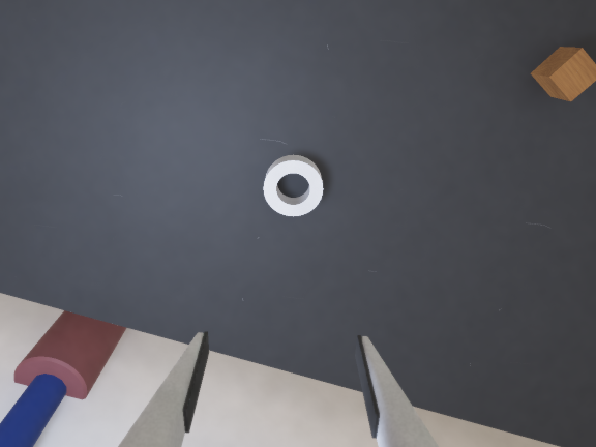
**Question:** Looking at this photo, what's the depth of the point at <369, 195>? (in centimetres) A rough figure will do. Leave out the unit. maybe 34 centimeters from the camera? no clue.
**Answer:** 41

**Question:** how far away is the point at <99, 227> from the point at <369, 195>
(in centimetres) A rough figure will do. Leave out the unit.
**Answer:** 28

